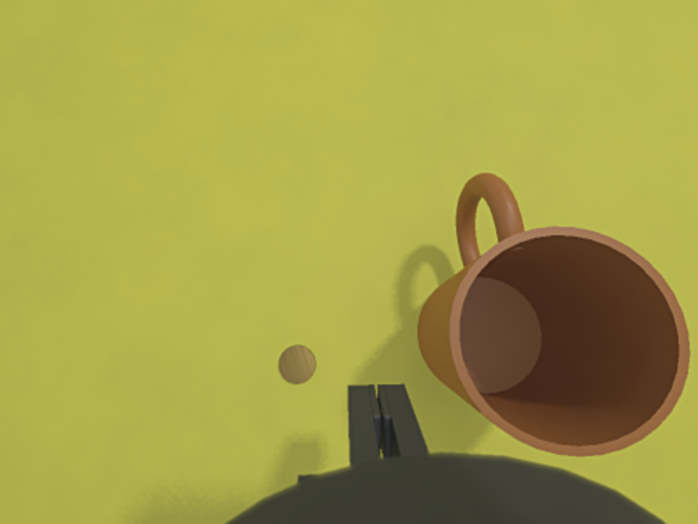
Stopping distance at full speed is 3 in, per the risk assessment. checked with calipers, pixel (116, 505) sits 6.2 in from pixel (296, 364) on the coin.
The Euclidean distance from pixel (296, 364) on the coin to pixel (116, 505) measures 6.2 in.
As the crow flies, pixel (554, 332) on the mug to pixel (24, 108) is 17.5 in.
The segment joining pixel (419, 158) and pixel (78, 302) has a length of 11 in.
